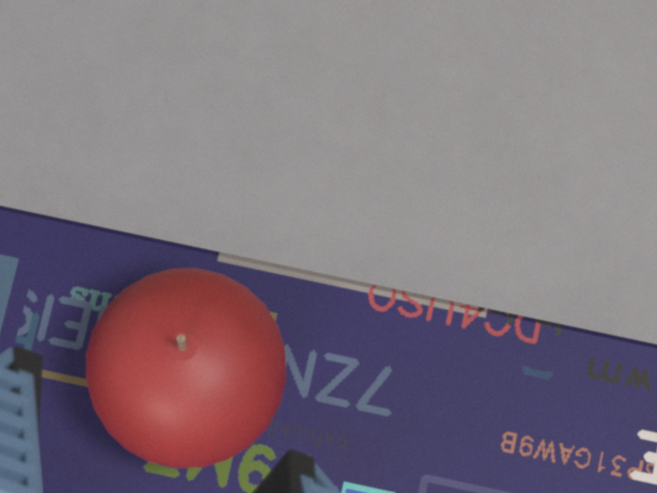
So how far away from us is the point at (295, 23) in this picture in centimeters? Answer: ~181.6 centimetres
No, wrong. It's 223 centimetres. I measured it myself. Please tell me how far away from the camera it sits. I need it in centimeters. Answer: 223 centimetres
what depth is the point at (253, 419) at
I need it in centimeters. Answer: ~91.4 centimetres
